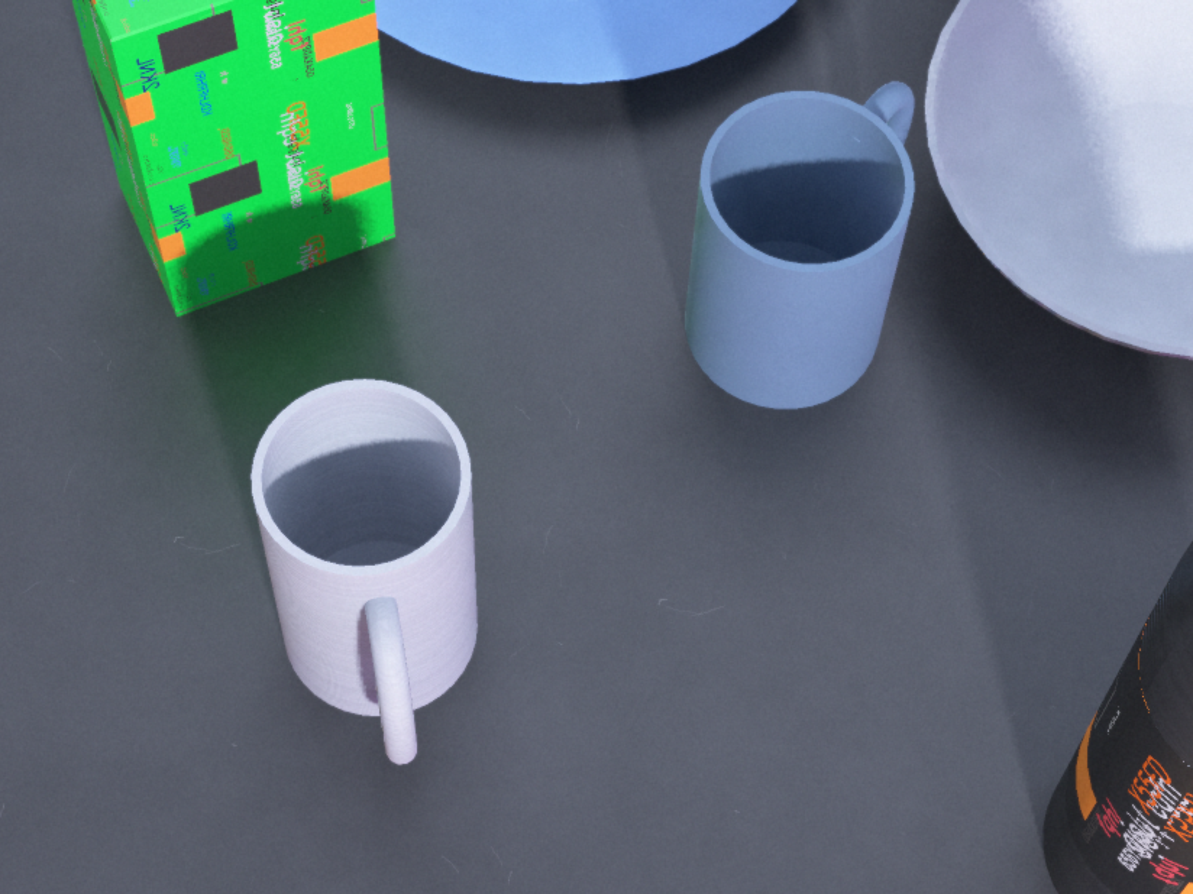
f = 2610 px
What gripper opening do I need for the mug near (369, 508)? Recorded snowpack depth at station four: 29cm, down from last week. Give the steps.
Depth ≈ 80.8 cm
Edge pixels: (272, 576), (474, 567)
Size in pixels = √((474 − 272)² + (576 − 567)²) = 202 px
True size = depth × size in pixels ÷ focal length = 80.8 × 202 ÷ 2610 = 6.3 cm
